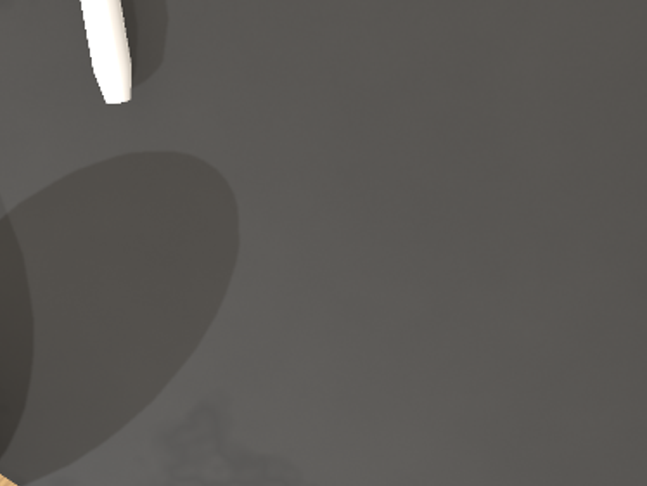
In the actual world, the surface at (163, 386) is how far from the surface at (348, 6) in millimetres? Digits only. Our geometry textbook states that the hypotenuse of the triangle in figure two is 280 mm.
104

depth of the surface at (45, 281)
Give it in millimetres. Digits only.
222

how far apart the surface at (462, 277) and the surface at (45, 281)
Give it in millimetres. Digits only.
101

